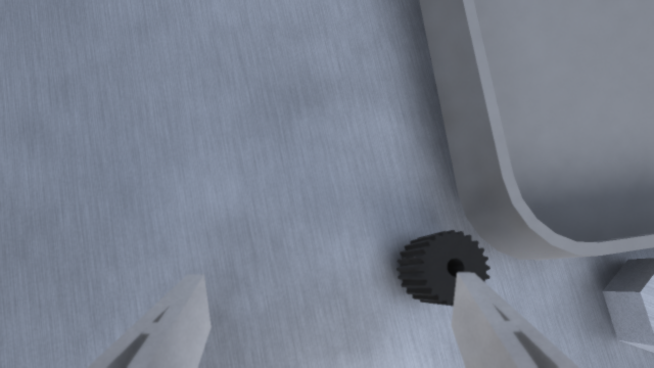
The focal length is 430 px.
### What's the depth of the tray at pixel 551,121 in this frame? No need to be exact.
about 7 inches

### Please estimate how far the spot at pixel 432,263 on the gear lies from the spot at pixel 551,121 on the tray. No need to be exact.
about 3 inches

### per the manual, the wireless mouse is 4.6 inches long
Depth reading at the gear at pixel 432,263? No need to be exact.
about 5 inches

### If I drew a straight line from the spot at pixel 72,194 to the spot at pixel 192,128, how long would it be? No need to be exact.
about 2 inches

